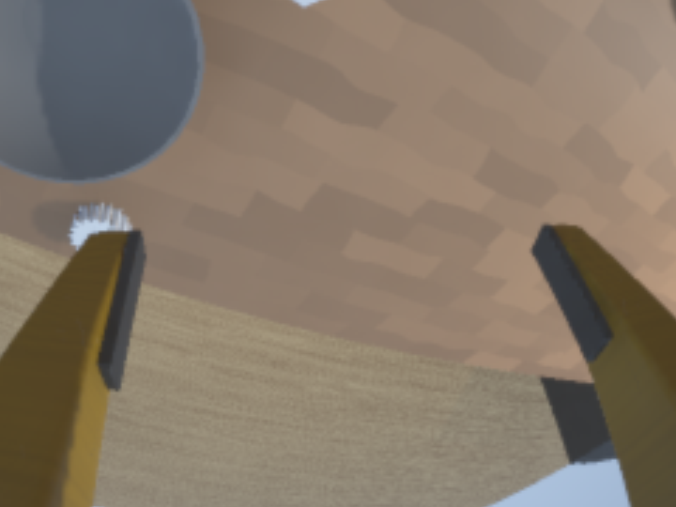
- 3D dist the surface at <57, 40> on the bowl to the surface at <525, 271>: 440 mm
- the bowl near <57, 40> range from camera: 242 mm
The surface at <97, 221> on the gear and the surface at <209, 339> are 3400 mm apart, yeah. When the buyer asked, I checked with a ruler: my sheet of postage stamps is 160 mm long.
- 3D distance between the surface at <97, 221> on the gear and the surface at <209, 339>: 3400 mm
